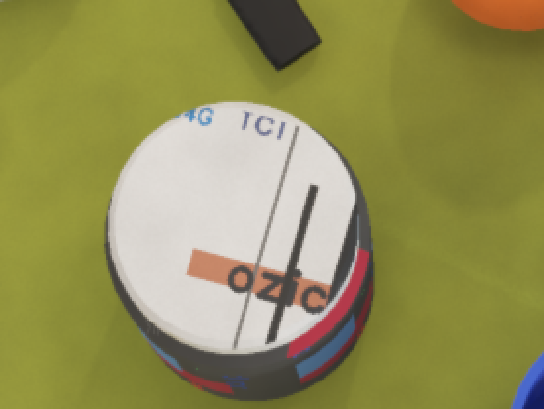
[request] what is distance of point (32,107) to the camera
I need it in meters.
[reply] 0.907
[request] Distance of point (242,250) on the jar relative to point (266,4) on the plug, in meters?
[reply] 0.141
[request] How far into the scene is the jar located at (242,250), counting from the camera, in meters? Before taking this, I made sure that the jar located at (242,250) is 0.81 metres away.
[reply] 0.81
